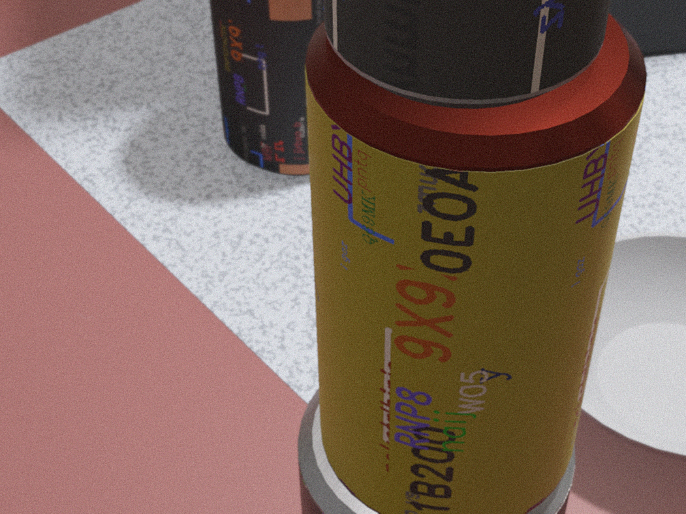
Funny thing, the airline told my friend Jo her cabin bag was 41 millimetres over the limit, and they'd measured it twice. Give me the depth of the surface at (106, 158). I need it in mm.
623
